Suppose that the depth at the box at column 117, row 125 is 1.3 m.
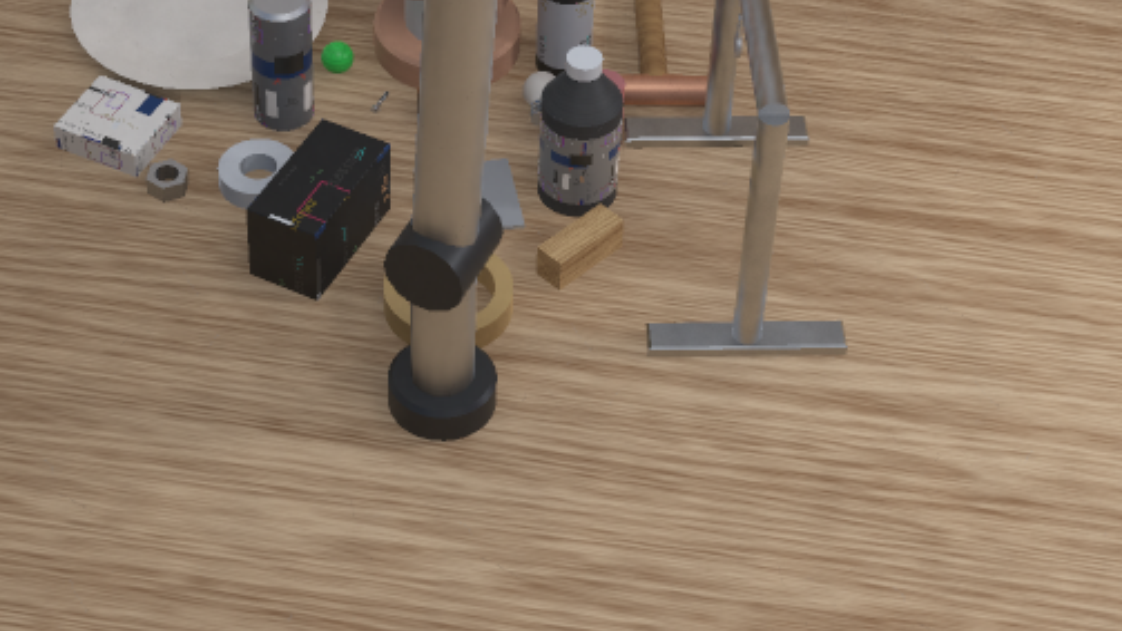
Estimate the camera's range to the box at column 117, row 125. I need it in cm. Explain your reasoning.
Depth = 130.0 cm (from the question)
So the depth is 130.0 cm.
